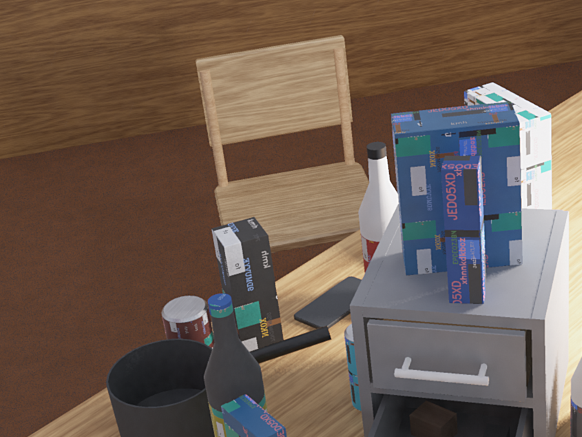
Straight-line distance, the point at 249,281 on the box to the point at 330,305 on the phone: 0.7 feet.
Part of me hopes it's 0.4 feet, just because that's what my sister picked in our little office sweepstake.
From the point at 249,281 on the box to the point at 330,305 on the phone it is 0.7 feet.
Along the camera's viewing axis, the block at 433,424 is 5.2 feet out.
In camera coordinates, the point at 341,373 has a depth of 5.9 feet.
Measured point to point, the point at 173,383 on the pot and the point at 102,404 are 0.4 feet apart.
